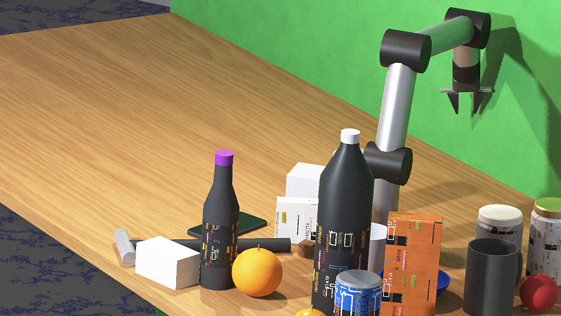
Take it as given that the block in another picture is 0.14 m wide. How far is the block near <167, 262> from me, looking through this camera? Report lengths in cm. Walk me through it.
True span ≈ 7.3 cm
Edge pixels: (159, 282), (176, 243)
Apparent span = √((176 − 159)² + (282 − 243)²) = 43 px
Focal length ≈ 2950 px
Distance from the camera = focal length × true span ÷ apparent span = 2950 × 7.3 ÷ 43 = 500.8 cm
